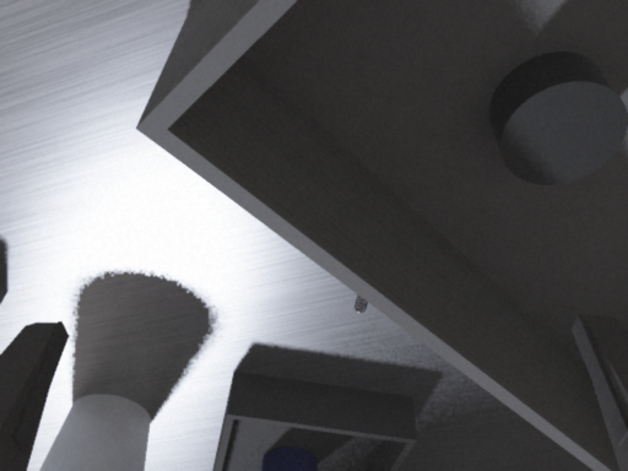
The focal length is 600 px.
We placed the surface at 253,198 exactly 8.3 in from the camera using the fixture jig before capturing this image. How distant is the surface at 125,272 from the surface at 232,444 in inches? 8.1 in
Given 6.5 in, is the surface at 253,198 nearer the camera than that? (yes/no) no
